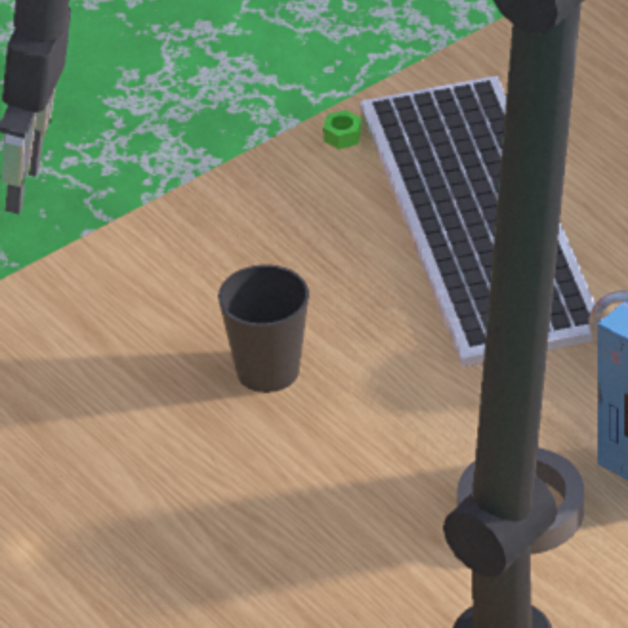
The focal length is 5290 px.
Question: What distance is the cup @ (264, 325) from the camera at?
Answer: Approximately 448 centimeters.

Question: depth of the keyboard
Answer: Approximately 471 centimeters.

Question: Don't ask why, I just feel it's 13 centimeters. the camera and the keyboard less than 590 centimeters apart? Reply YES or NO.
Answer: YES.

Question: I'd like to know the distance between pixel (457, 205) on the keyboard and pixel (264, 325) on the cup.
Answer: Approximately 30 centimeters.

